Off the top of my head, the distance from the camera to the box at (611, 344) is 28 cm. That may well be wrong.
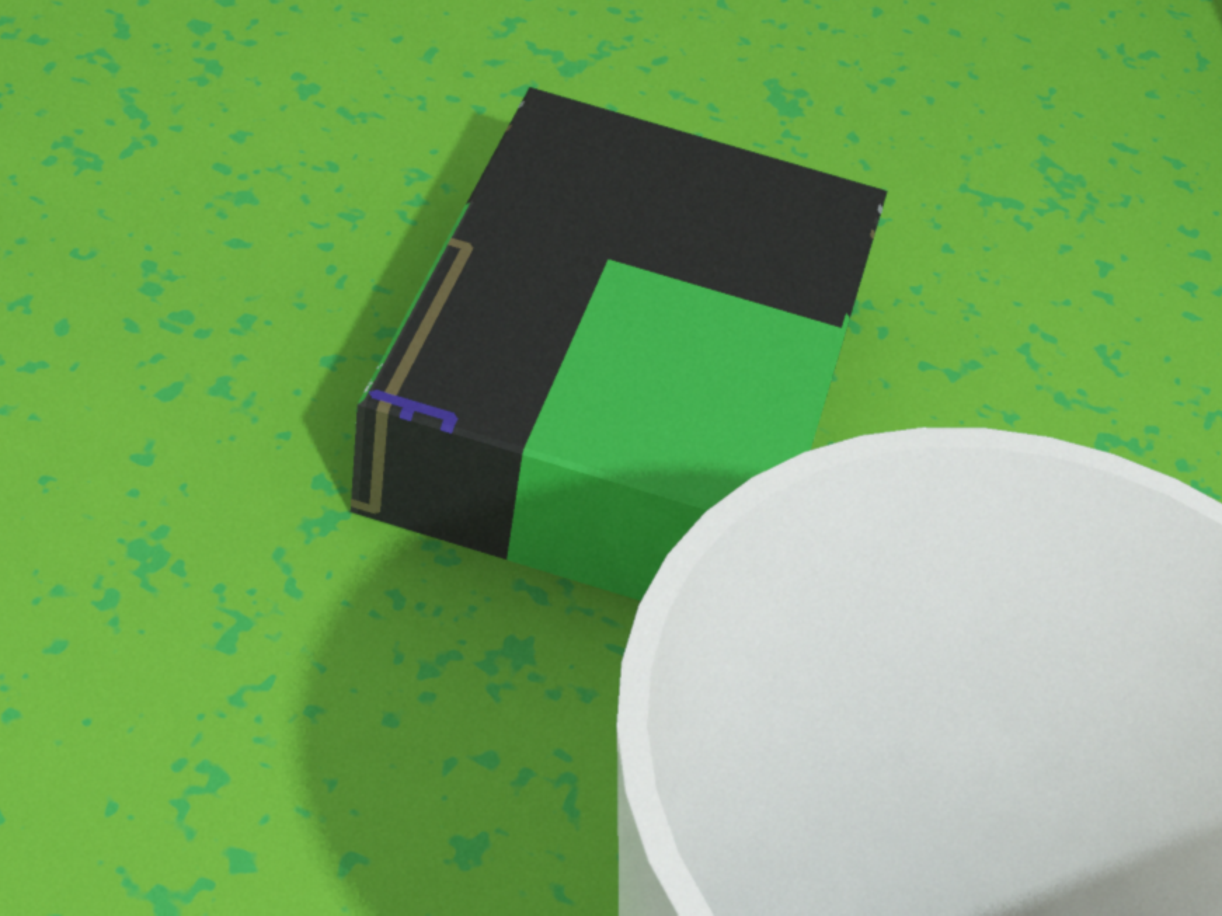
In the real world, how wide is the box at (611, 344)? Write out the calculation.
Distance from the camera ≈ 34.2 cm
Edge pixels: (418, 291), (821, 412)
Span in pixels = √((821 − 418)² + (412 − 291)²) = 421 px
Focal length ≈ 2070 px
Physical span = distance from the camera × span in pixels ÷ focal length = 34.2 × 421 ÷ 2070 = 7.0 cm
